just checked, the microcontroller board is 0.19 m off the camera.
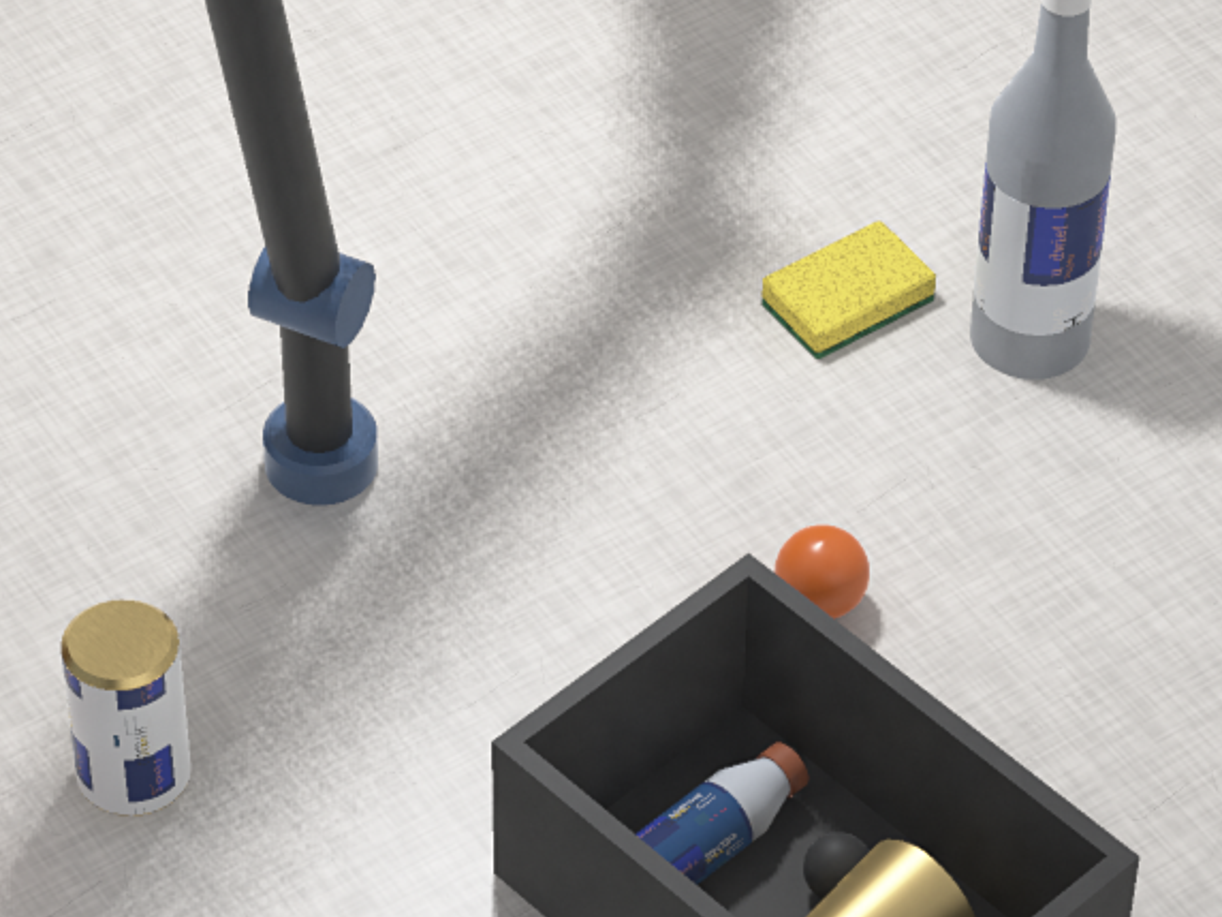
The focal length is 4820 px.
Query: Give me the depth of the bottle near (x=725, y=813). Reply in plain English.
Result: I'd estimate 2.72 m.
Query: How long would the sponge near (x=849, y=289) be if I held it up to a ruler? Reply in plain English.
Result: It measures roughly 0.1 m.
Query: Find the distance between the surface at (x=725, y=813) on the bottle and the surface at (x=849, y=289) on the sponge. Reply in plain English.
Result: Around 0.44 m, point to point.
